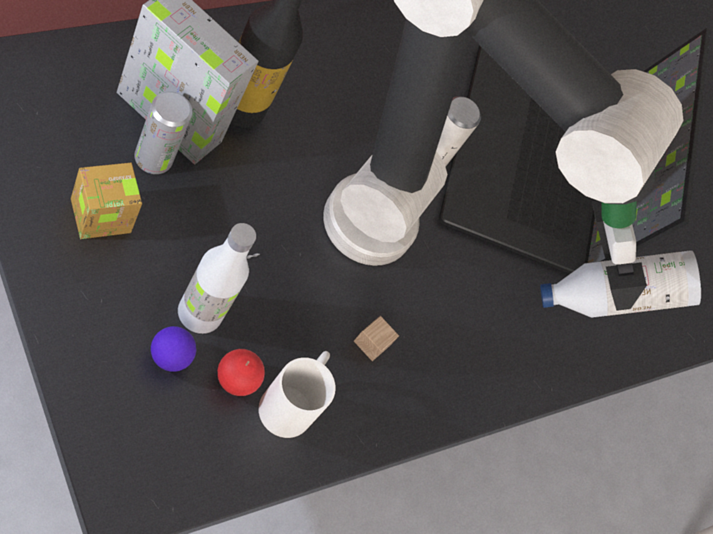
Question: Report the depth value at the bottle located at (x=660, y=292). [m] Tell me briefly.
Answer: Approximately 1.58 m.

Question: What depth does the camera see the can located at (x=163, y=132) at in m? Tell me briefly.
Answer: The depth is 1.64 m.

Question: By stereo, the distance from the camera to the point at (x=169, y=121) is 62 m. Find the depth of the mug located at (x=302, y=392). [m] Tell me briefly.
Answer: Around 1.66 m.

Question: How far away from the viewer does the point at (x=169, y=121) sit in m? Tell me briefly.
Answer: Roughly 1.62 m. The 62 m figure must have the wrong number or unit.

